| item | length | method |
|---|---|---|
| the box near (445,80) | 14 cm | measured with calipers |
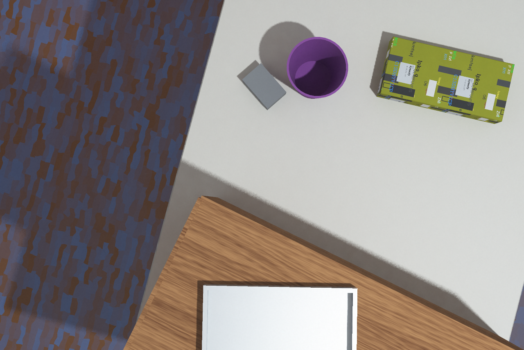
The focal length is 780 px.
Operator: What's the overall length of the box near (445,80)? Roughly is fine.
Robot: 14 cm
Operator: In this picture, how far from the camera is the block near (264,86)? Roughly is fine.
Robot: 87 cm
